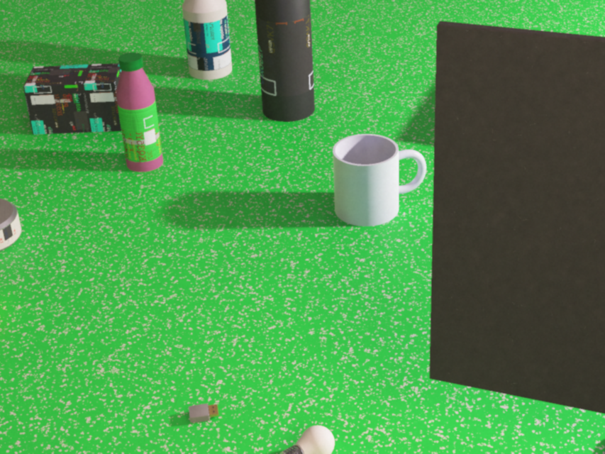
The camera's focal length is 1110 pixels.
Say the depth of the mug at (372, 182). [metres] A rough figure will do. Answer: Close to 1.31m.
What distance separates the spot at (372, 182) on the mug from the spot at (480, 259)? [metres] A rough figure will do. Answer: The distance is about 0.44m.
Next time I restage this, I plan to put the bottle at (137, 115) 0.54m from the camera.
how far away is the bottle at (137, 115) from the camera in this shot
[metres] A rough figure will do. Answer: 1.43m.
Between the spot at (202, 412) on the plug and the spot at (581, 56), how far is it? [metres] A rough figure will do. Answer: About 0.51m.
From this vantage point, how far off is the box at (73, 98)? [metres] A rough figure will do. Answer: The camera is 1.55m from the box at (73, 98).
